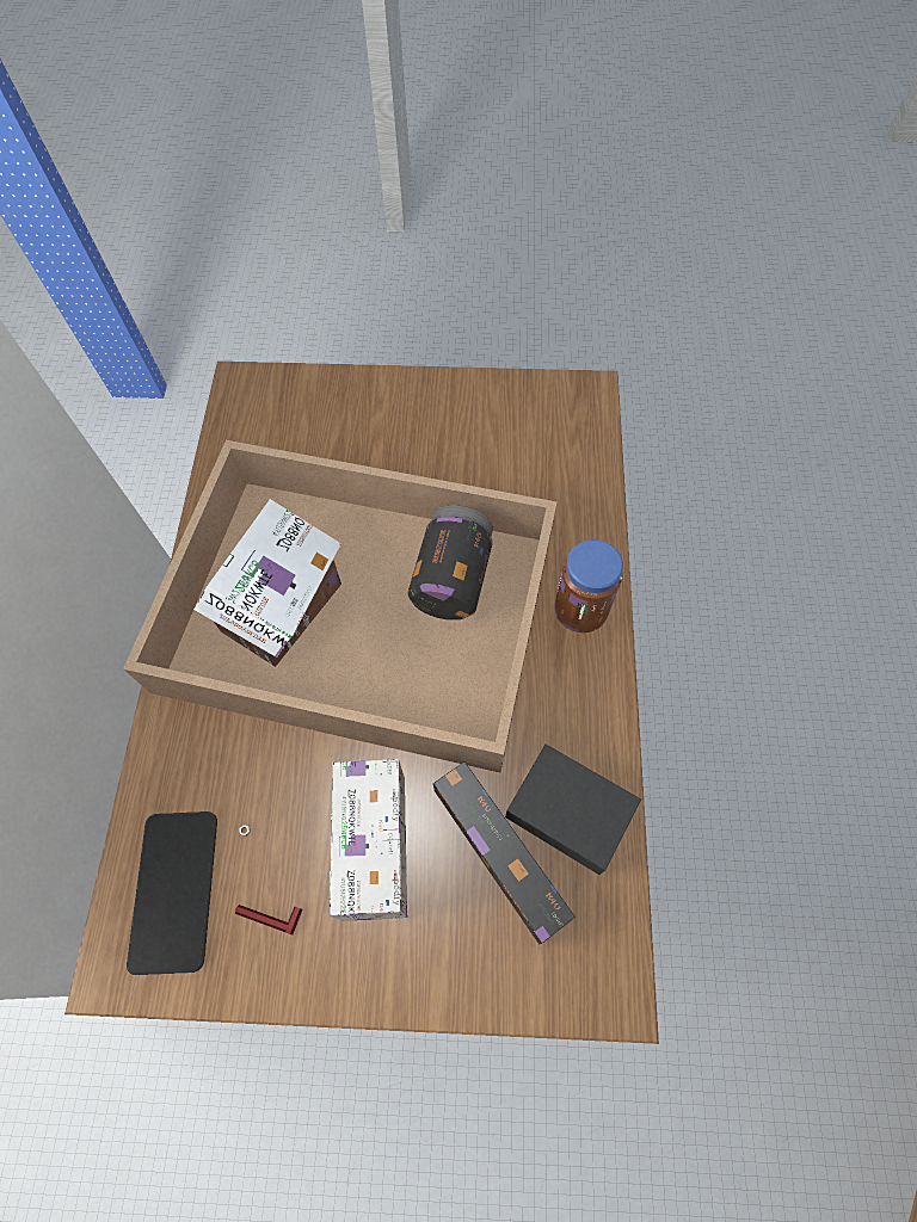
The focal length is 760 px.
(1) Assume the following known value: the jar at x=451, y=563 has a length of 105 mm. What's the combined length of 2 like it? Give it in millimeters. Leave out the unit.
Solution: 210
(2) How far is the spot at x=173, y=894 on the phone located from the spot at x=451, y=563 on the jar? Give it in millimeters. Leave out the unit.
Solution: 354
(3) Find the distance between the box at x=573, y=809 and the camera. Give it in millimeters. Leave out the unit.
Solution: 614
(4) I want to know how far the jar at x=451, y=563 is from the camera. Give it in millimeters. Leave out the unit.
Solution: 673
